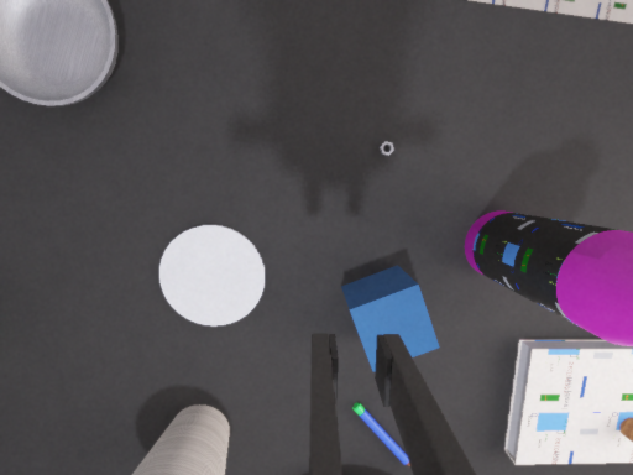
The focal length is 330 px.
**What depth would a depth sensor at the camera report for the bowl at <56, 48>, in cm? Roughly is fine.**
Measured from the camera, the bowl at <56, 48> is 24 cm away.

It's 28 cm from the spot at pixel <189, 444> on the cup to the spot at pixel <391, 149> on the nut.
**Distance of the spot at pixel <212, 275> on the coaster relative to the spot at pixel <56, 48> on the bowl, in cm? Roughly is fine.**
The 3D distance between the spot at pixel <56, 48> on the bowl and the spot at pixel <212, 275> on the coaster comes to 20 cm.

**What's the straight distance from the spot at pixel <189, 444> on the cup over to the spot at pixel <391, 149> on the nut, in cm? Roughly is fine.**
Between the spot at pixel <189, 444> on the cup and the spot at pixel <391, 149> on the nut, the distance is 28 cm.

